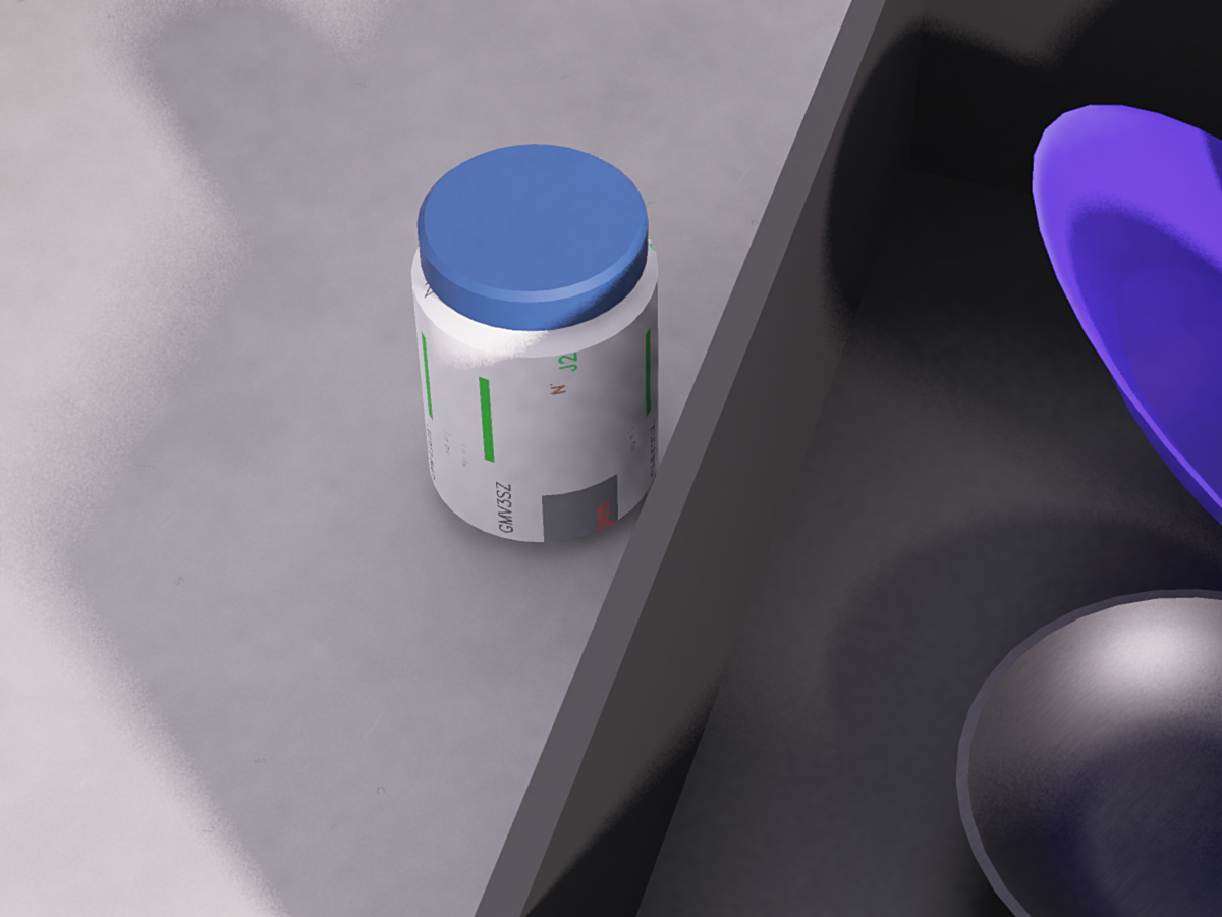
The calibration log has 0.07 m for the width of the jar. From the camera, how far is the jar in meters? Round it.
0.77
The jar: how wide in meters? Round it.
0.07
